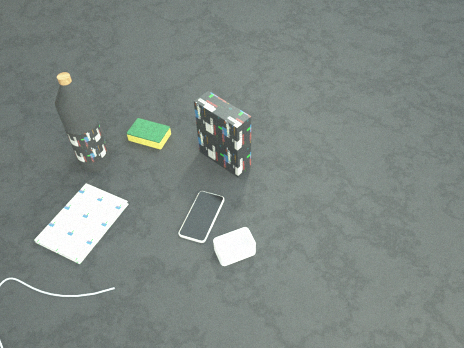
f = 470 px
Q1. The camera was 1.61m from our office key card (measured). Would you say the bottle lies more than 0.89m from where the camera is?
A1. Yes.

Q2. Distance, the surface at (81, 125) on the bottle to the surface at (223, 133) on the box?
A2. Measured in 3D, the distance from the surface at (81, 125) on the bottle to the surface at (223, 133) on the box is 0.37m.

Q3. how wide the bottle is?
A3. Width-wise, the bottle comes in at 0.09m.

